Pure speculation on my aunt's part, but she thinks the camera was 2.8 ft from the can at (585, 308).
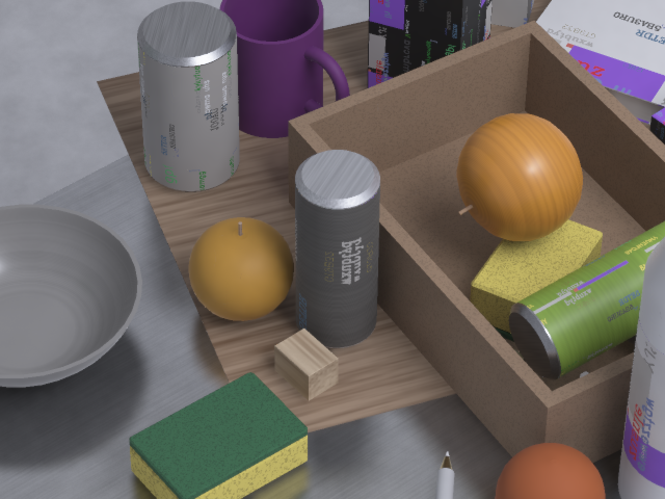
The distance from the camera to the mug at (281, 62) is 5.9 ft.
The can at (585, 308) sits 5.3 ft from the camera.
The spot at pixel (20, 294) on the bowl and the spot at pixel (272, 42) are 0.8 ft apart.
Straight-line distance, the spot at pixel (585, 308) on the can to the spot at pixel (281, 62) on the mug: 1.1 ft.
